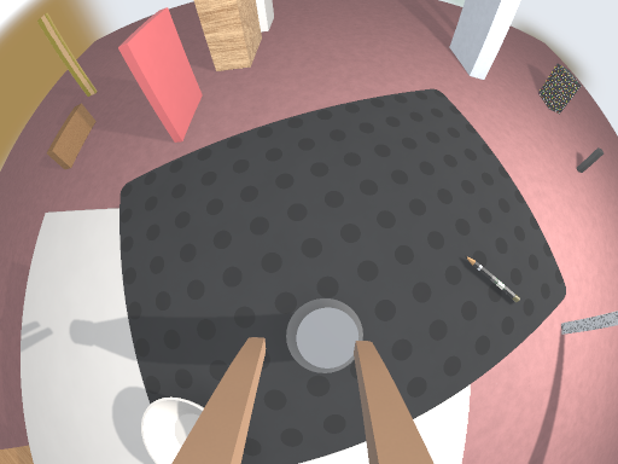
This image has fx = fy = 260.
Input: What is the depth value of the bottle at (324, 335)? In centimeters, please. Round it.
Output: 11
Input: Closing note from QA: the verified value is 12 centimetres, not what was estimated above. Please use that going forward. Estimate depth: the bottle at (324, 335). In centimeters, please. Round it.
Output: 12
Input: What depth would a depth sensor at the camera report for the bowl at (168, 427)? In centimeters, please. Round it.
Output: 21
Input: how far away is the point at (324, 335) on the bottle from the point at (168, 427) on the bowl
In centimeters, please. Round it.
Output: 27
